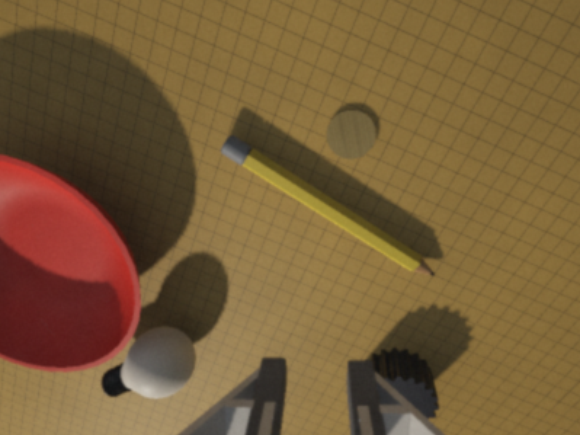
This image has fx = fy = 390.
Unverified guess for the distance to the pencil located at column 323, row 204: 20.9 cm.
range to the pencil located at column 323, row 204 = 18.3 cm.
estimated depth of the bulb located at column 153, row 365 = 20.7 cm.
